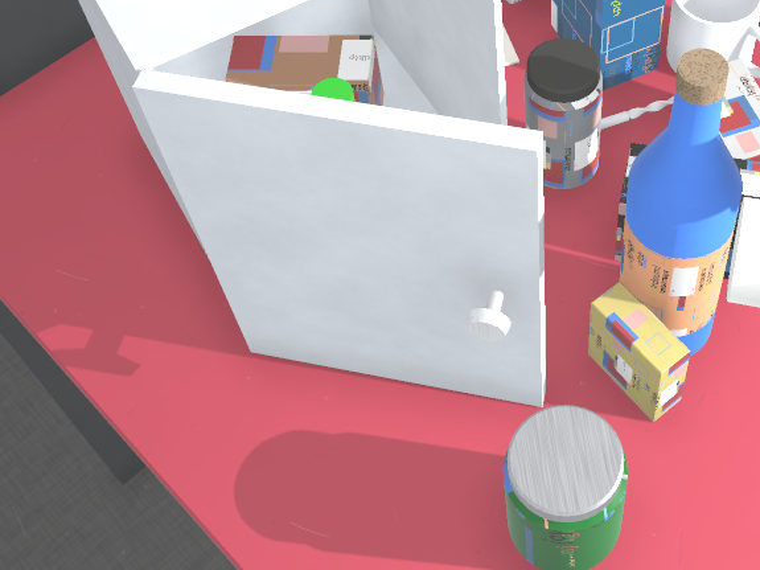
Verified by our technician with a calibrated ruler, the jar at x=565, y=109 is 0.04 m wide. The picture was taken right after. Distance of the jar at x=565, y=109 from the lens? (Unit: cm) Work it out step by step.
Real span ≈ 4.0 cm (as stated)
Edges: (525, 113), (600, 113)
Apparent span = 600 - 525 = 75 px
Focal length ≈ 1170 px
Depth = focal length * real span / apparent span = 1170 * 4.0 / 75 = 62.4 cm
